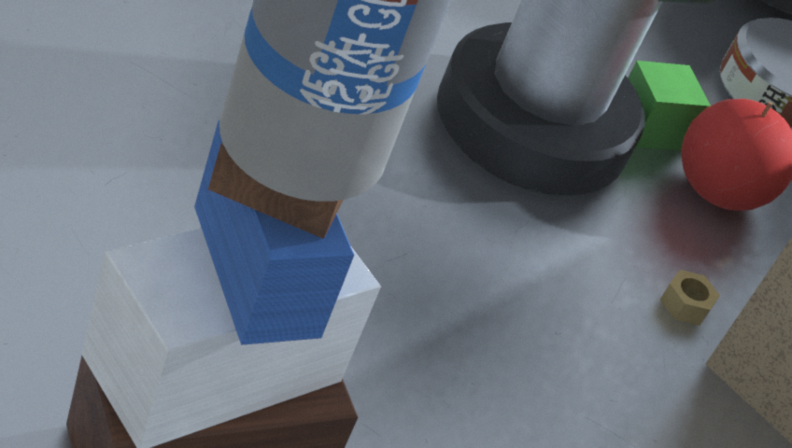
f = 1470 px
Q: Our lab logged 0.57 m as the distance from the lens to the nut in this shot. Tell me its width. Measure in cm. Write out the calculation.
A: Distance from the camera: about 57.0 cm, as given
Opposite edges: (670, 284), (709, 310)
Size in the image = sqrt((709 - 670)^2 + (310 - 284)^2) = 47 px
Real size = distance from the camera * size in the image / focal length = 57.0 * 47 / 1470 = 1.8 cm
